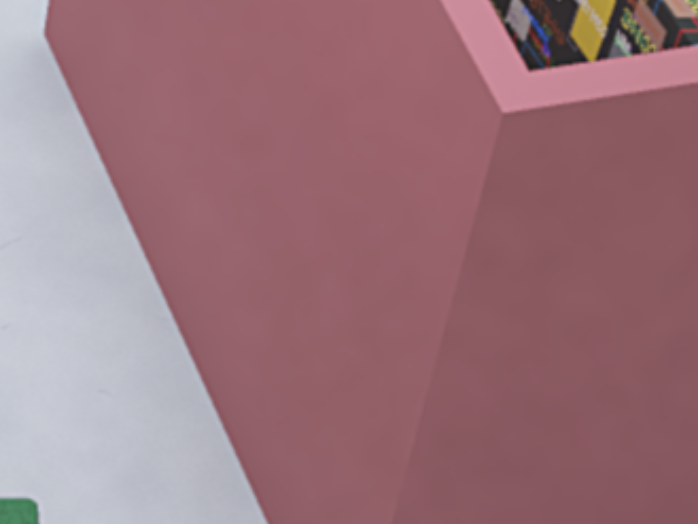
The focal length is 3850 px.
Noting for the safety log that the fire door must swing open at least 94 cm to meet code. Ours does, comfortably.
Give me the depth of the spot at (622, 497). 101 cm
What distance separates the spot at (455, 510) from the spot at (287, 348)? 7.4 cm
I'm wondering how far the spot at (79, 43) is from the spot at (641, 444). 25 cm
